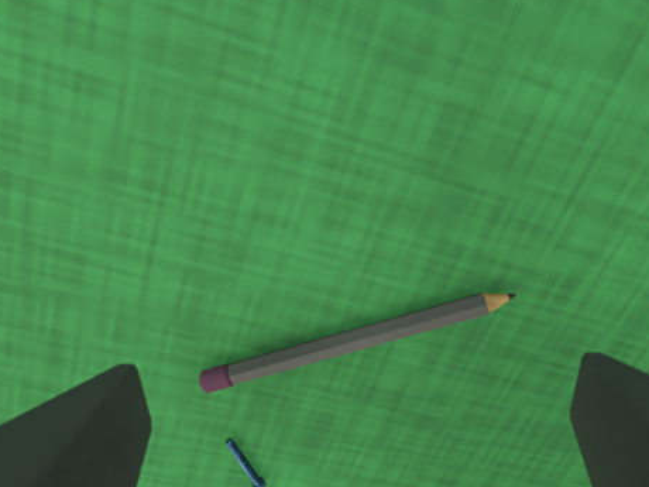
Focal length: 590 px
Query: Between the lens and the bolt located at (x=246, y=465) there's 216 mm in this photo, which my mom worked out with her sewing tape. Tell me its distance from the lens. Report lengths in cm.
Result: 21.6
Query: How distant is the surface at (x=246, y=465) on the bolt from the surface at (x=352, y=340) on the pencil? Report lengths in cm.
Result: 7
